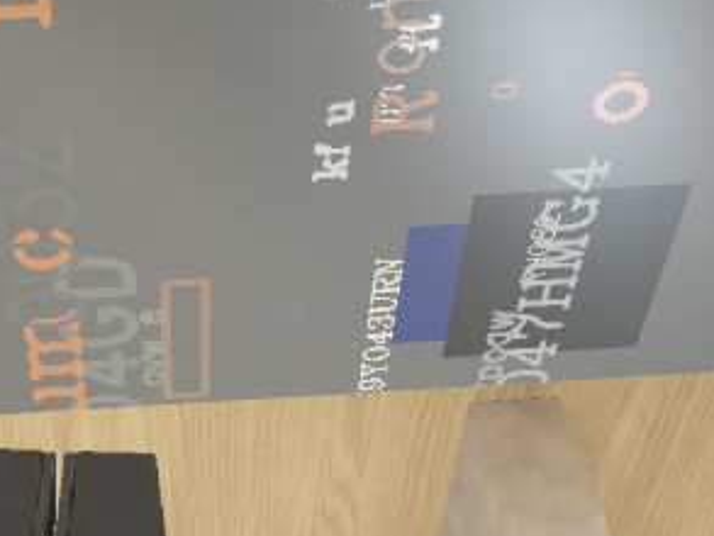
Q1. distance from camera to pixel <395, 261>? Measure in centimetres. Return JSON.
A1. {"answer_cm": 37.2}

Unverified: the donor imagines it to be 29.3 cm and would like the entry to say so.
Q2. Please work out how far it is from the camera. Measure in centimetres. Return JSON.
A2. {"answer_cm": 37.2}

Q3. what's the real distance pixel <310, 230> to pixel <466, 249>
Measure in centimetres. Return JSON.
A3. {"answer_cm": 4.7}

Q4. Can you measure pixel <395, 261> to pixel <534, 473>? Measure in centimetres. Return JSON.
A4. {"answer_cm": 146.6}

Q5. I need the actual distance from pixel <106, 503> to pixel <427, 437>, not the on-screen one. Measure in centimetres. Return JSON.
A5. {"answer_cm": 180}

